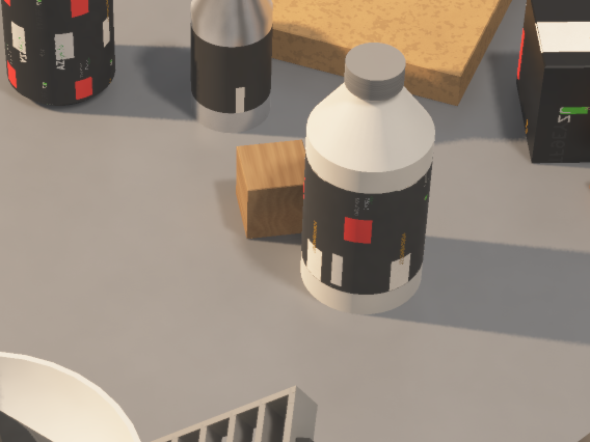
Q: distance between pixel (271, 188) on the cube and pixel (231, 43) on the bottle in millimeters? 95 millimetres
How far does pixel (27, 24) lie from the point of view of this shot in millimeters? 1244 millimetres
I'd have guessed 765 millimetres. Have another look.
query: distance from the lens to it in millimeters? 1244 millimetres
